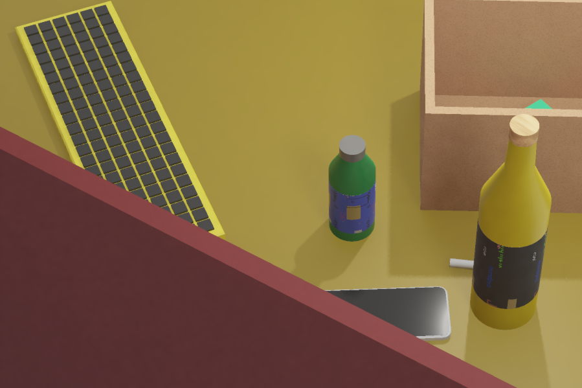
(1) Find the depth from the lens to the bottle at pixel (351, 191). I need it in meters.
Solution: 1.85 m
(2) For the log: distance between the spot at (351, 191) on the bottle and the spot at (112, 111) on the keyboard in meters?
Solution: 0.36 m
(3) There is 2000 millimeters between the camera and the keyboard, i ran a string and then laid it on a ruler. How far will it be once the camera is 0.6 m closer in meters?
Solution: 1.4 m
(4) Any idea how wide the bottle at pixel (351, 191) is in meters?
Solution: 0.05 m
